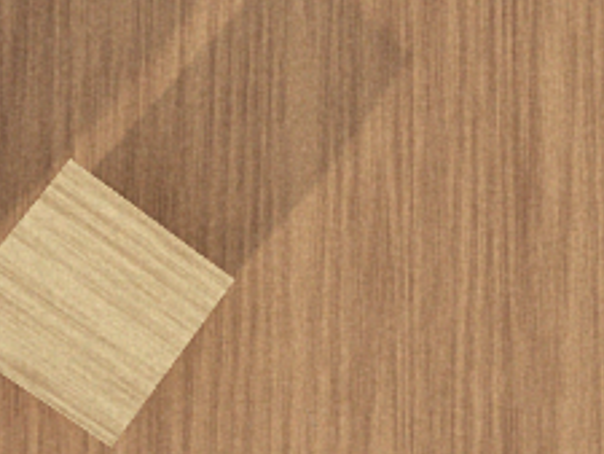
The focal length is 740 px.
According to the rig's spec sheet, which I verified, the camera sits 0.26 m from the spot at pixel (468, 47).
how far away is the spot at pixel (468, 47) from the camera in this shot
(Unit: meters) The stated value is 0.26 m.
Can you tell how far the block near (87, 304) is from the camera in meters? 0.183 m.
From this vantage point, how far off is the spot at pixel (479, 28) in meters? 0.261 m from the camera.
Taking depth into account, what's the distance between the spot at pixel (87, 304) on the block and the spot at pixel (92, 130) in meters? Straight line: 0.072 m.
